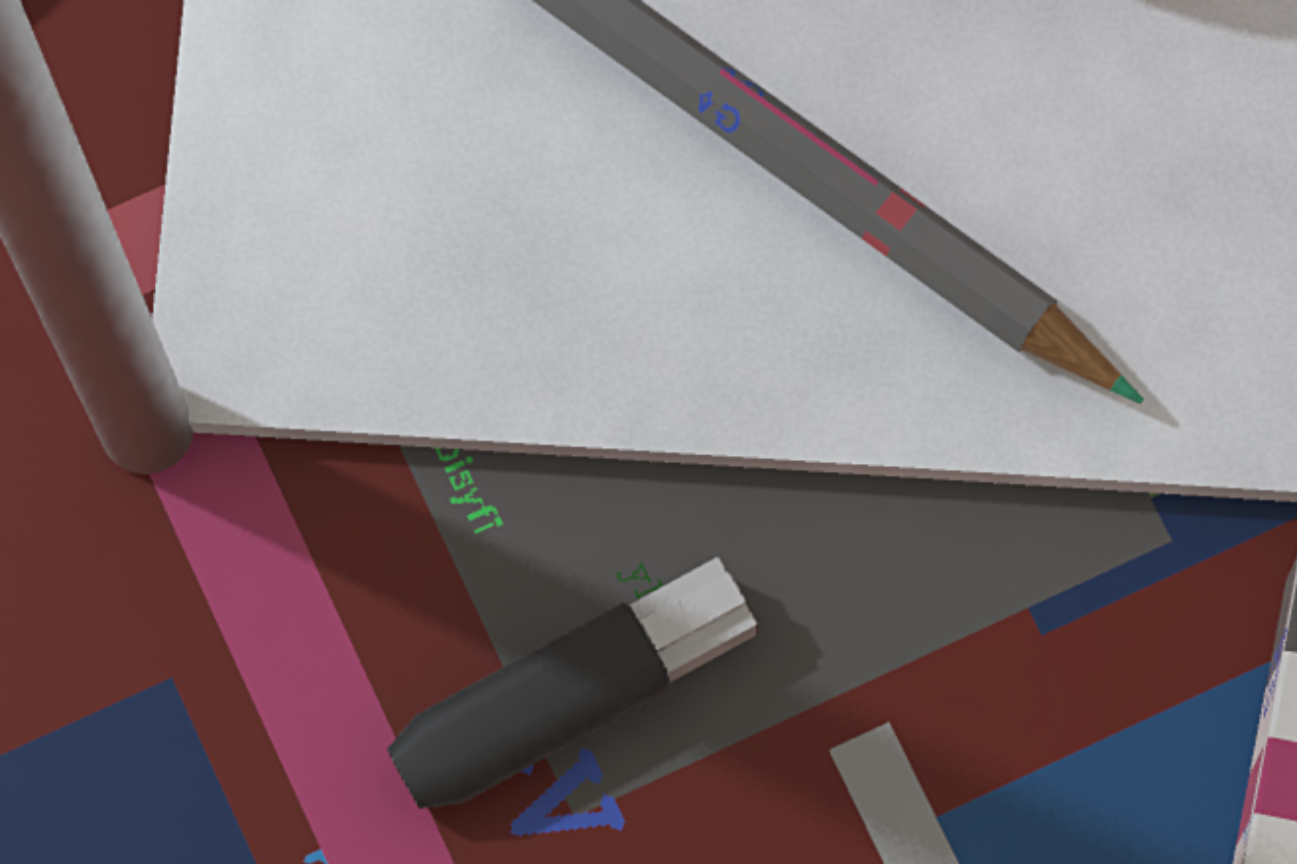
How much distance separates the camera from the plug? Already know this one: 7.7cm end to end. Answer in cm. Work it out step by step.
Actual size = 7.7 cm, as given
Endpoints: (402, 779), (740, 594)
Size in the image = sqrt((740 - 402)^2 + (779 - 594)^2) = 385 px
Focal length: about 4780 px
Distance = focal length * actual size / size in the image = 4780 * 7.7 / 385 = 95.6 cm
